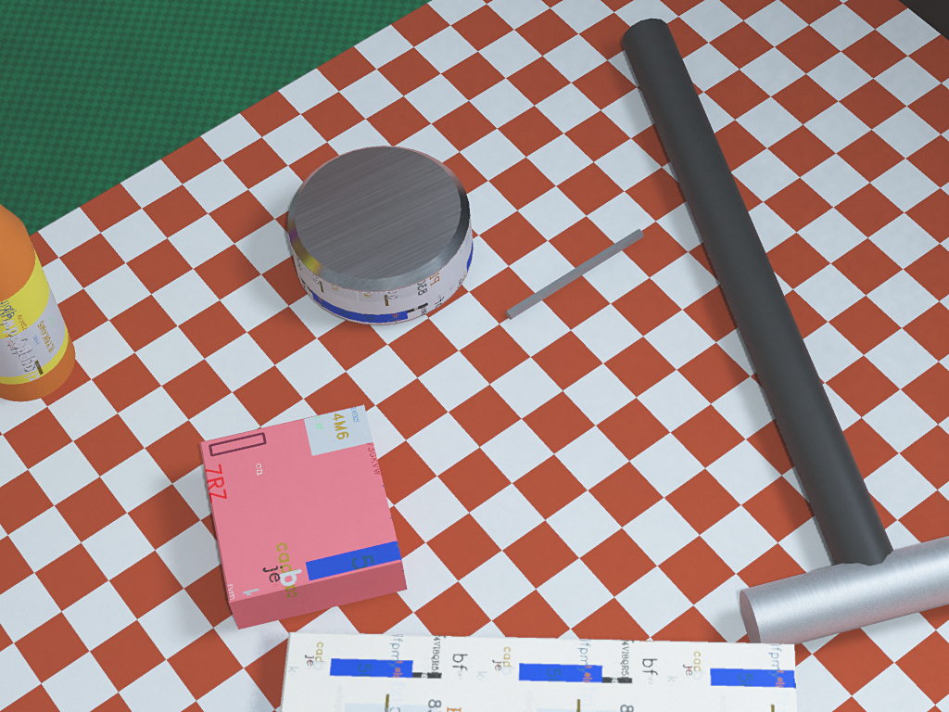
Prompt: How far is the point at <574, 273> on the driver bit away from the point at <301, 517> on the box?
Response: 184 mm

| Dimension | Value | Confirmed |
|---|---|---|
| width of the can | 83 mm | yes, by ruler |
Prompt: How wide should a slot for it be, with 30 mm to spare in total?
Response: 113 mm

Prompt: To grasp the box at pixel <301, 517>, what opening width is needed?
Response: 72 mm

